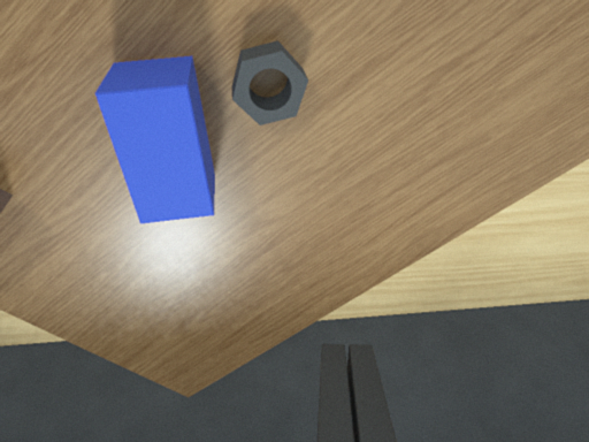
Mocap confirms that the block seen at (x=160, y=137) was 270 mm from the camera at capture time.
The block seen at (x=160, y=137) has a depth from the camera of 270 mm.
